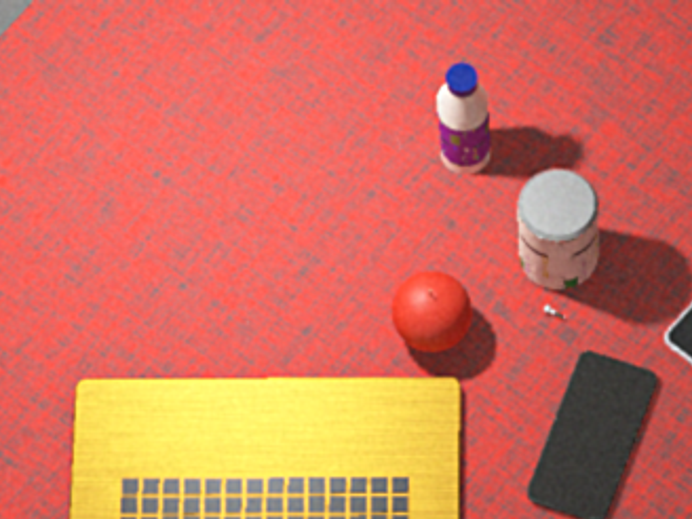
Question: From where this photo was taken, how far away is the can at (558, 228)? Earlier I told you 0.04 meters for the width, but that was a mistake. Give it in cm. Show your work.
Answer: Physical size ≈ 7.1 cm
Edge pixels: (520, 228), (598, 228)
Size in the image = 598 - 520 = 78 px
Focal length ≈ 3680 px
Depth = focal length * physical size / size in the image = 3680 * 7.1 / 78 = 335.0 cm
